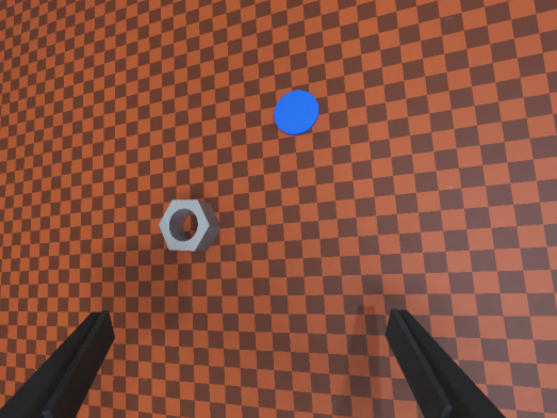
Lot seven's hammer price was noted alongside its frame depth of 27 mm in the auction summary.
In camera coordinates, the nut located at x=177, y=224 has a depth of 171 mm.
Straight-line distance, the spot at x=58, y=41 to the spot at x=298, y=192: 207 mm.
